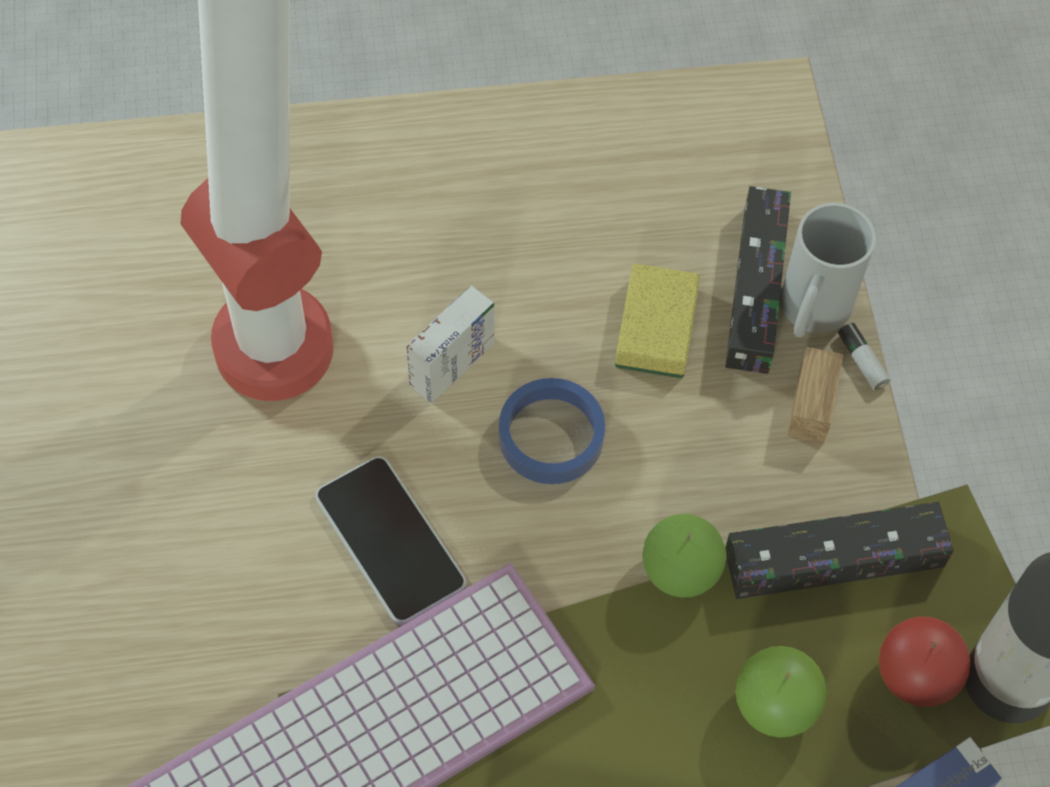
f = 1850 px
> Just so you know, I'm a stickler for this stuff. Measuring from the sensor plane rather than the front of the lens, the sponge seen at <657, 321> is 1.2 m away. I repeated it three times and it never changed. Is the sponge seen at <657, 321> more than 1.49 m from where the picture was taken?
no
